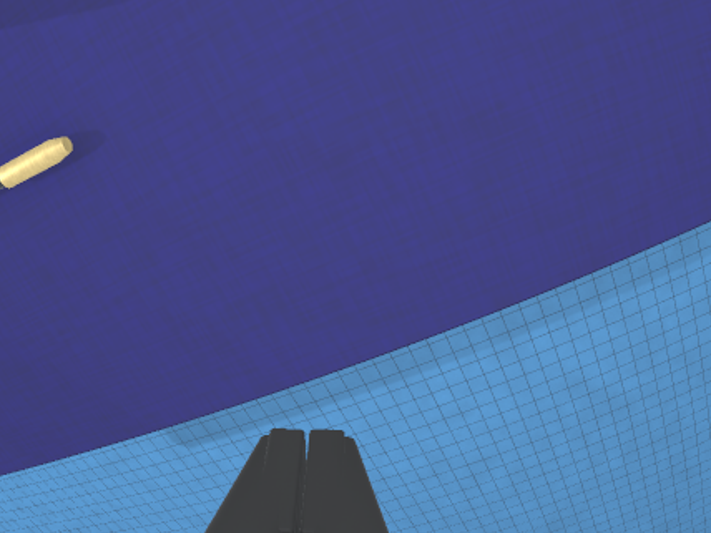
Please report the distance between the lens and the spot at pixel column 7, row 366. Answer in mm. about 258 mm
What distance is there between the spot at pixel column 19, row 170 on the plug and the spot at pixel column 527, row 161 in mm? about 191 mm
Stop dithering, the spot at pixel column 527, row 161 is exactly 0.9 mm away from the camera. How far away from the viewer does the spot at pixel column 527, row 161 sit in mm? Roughly 206 mm. The 0.9 mm figure must have the wrong number or unit.
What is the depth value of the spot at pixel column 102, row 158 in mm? about 212 mm
